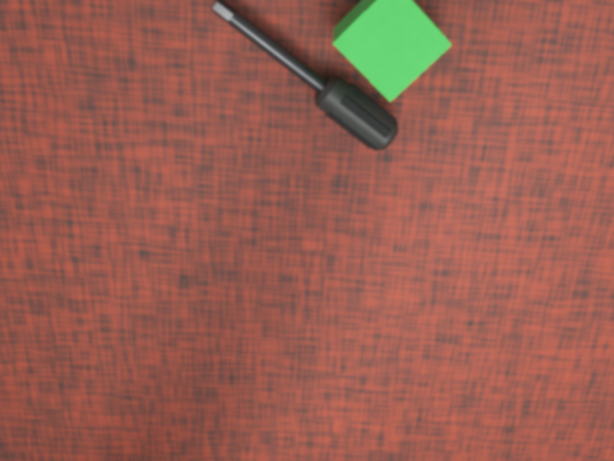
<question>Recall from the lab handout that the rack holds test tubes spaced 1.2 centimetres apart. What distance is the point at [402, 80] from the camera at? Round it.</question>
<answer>30 centimetres</answer>
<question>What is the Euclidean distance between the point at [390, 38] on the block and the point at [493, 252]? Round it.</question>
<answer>15 centimetres</answer>
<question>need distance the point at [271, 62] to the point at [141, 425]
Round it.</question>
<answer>26 centimetres</answer>
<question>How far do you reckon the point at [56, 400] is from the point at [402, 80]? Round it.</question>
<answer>31 centimetres</answer>
